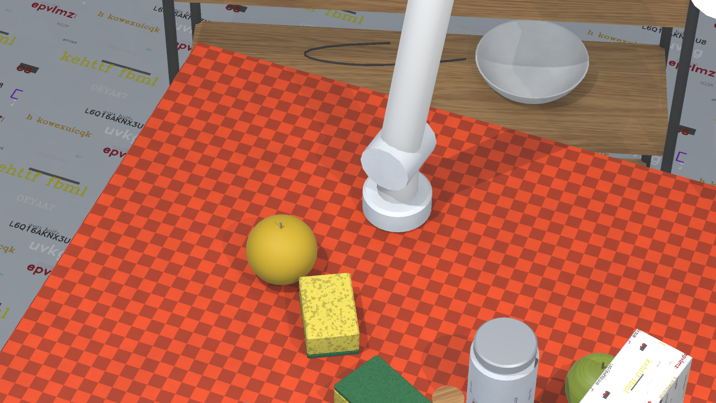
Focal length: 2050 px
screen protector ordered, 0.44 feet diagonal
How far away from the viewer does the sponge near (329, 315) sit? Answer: About 7.5 feet.
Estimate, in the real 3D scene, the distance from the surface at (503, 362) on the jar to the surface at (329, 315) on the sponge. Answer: About 0.8 feet.
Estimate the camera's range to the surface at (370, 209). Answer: About 7.9 feet.
